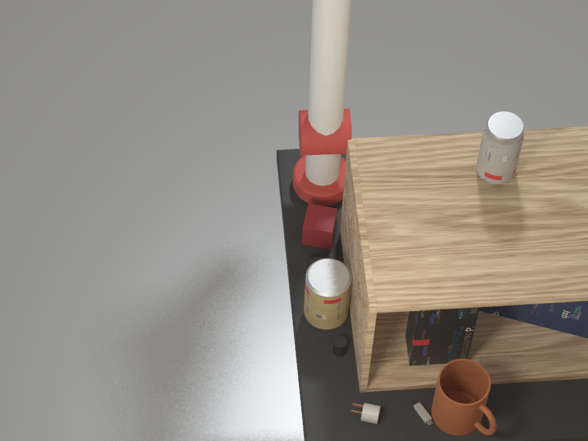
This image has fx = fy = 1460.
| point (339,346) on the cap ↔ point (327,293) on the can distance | 0.1 meters |
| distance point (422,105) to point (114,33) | 0.78 meters |
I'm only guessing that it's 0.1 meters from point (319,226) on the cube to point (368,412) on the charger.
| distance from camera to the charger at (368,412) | 2.3 meters |
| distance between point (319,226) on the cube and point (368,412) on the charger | 0.35 meters |
